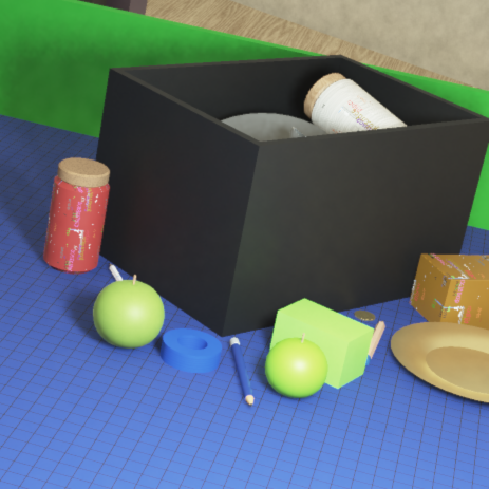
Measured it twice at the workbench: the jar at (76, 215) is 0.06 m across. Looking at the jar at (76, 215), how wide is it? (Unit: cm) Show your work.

Physical span ≈ 6.0 cm (from the question)
There's nothing to calculate: the width is 6.0 cm.
